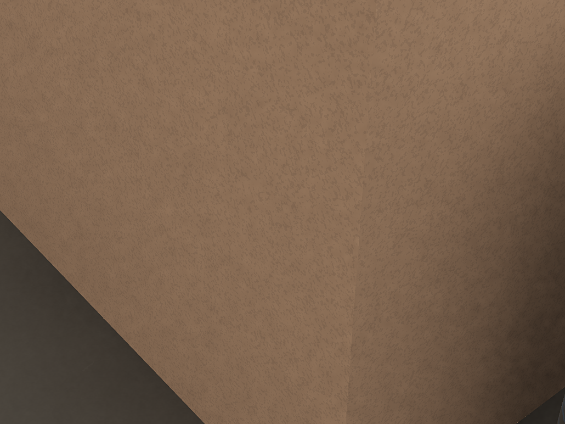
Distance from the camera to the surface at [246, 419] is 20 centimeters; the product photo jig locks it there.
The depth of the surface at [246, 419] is 20 centimeters.
